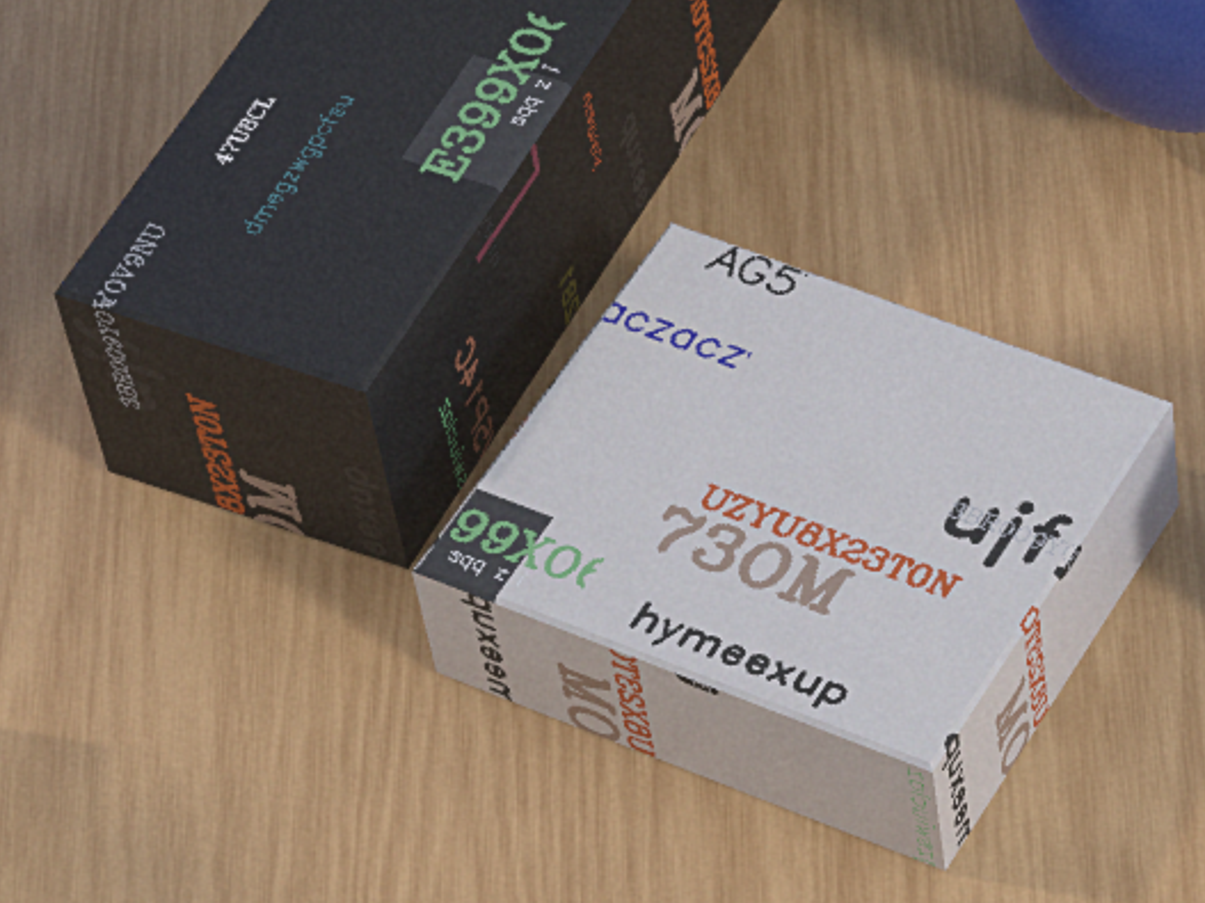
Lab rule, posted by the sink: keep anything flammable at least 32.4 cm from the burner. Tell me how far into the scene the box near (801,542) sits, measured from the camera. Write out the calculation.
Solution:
Real size ≈ 8.7 cm
Edges: (521, 427), (1087, 648)
Size in the image = √((1087 − 521)² + (648 − 427)²) = 608 px
Focal length ≈ 5470 px
Depth = focal length × real size / size in the image = 5470 × 8.7 / 608 = 78.3 cm
